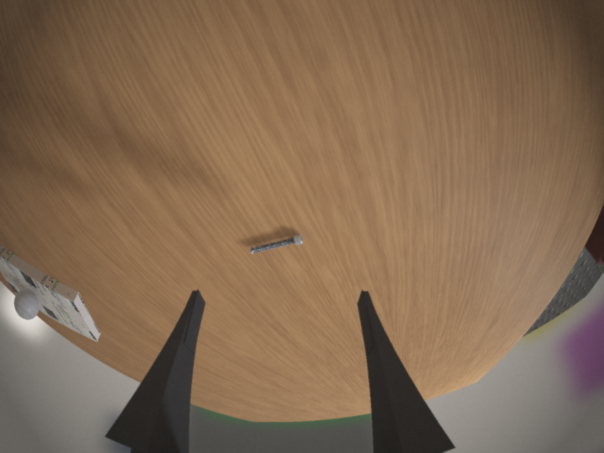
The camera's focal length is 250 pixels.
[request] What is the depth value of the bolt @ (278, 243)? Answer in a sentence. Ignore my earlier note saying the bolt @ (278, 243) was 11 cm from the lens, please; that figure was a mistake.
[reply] The depth is 14.8 cm.
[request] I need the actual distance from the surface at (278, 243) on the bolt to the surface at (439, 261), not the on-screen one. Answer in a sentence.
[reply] My estimate is 12.3 cm.
